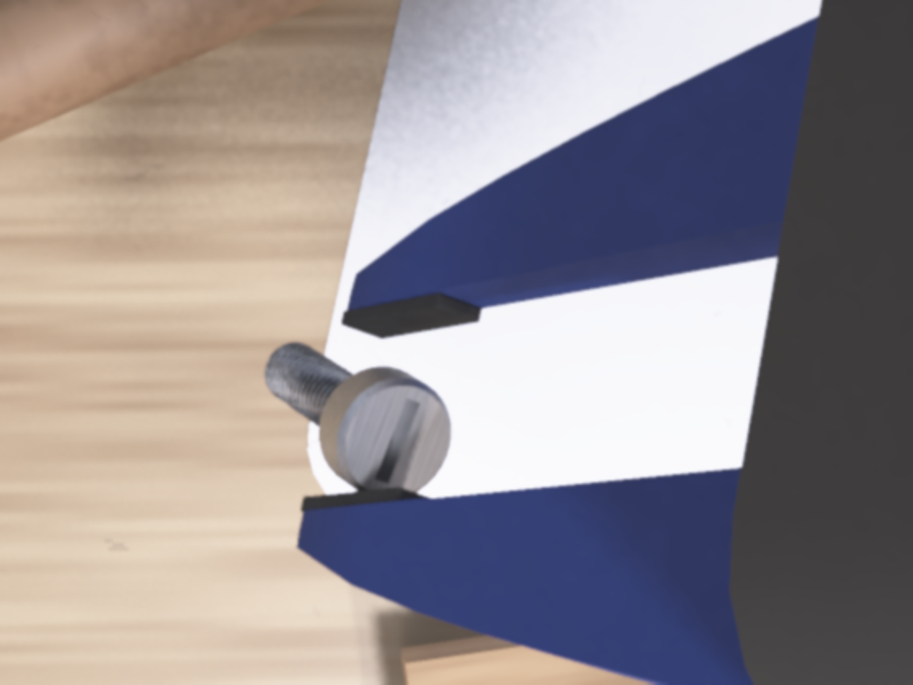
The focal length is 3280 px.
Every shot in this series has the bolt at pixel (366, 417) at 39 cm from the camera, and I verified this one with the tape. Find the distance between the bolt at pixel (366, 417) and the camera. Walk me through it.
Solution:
Distance = 39.0 cm (as stated)
So the depth is 39.0 cm.
